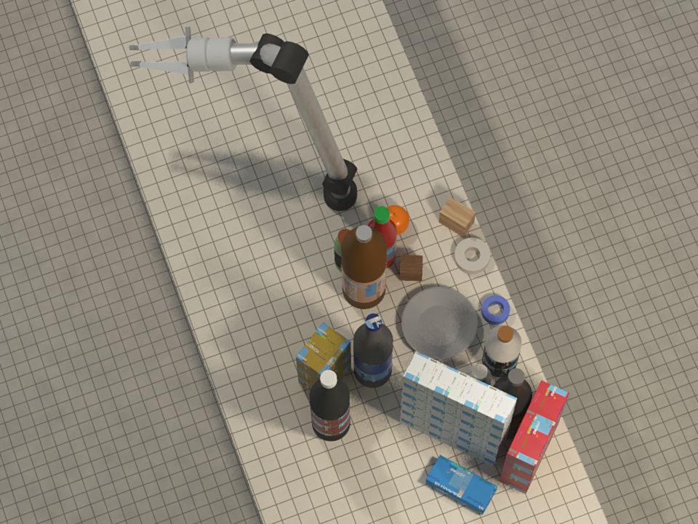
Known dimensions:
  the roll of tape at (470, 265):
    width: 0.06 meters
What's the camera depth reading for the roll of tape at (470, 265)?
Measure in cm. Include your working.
Actual size = 6.0 cm (as stated)
Edges: (454, 256), (489, 256)
Size in pixels = 489 − 454 = 35 px
Focal length ≈ 1940 px
Distance = focal length × actual size / size in pixels = 1940 × 6.0 / 35 = 332.6 cm
